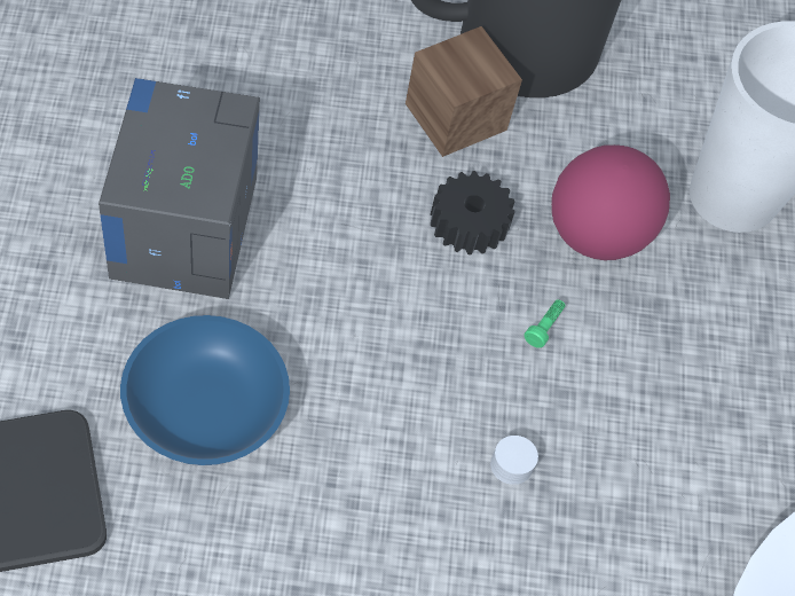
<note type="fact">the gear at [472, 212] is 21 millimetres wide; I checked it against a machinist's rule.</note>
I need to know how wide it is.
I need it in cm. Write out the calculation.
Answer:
Actual size = 2.1 cm (given)
There's nothing to calculate: the width is 2.1 cm.
